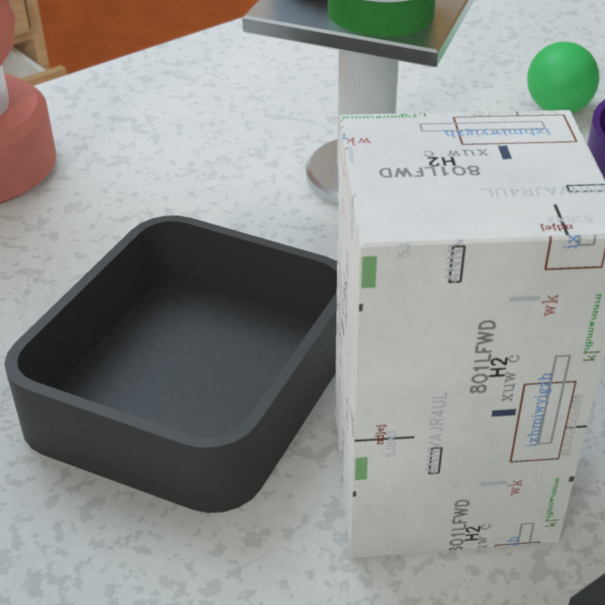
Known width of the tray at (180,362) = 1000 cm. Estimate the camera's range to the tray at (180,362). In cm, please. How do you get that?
1000 cm can't be right, so I'll go by the picture.
Actual size: about 10.5 cm
Endpoints: (51, 307), (316, 404)
Size in pixels = sqrt((316 - 51)^2 + (404 - 307)^2) = 282 px
Focal length: about 1030 px
Distance from the camera = focal length * actual size / size in pixels = 1030 * 10.5 / 282 = 38.4 cm
